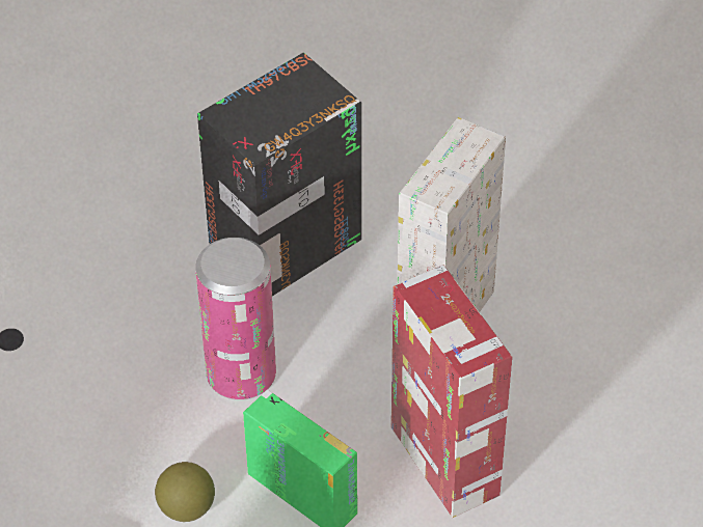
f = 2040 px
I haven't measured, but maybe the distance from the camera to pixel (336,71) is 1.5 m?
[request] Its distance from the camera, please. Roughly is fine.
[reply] Around 1.8 m
